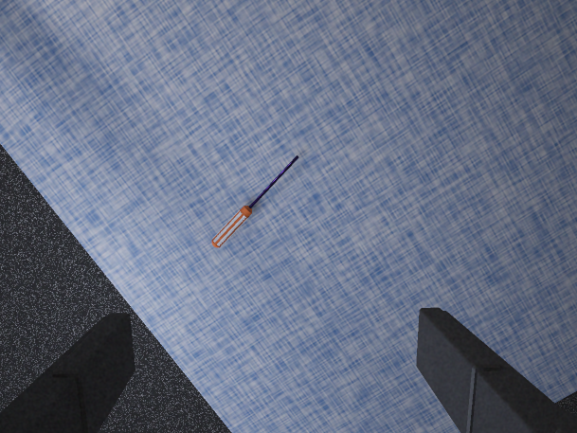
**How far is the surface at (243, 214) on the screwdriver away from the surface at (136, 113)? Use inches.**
I get 6.4 in.

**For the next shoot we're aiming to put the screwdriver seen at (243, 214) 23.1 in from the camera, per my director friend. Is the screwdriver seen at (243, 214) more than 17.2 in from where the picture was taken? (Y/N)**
N.

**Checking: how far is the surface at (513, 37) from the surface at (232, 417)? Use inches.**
That's roughly 22.1 in.

